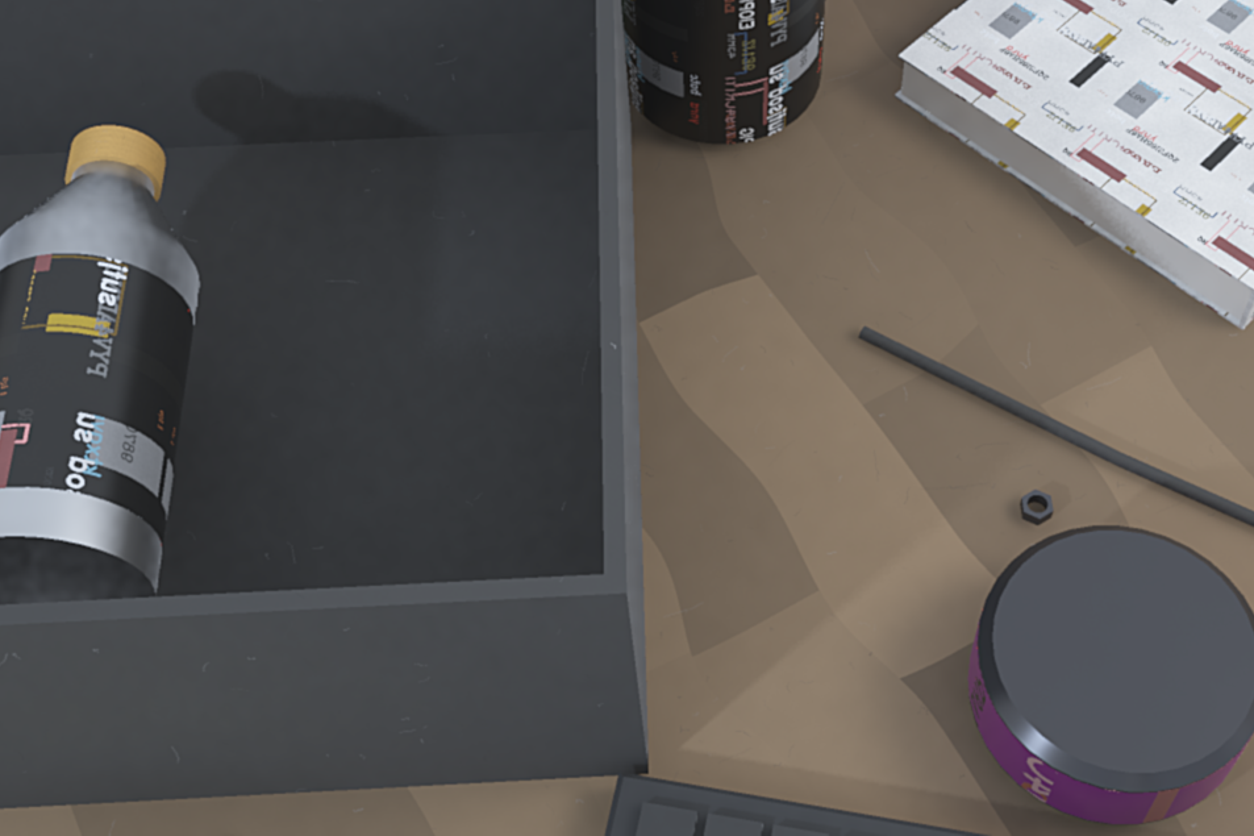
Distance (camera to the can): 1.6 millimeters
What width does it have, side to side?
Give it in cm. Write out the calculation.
1.6 millimeters can't be right, so I'll go by the picture.
Depth ≈ 51.5 cm
Endpoints: (983, 608), (1247, 740)
Apparent span = √((1247 − 983)² + (740 − 608)²) = 295 px
Focal length ≈ 1780 px
True span = depth × apparent span ÷ focal length = 51.5 × 295 ÷ 1780 = 8.5 cm
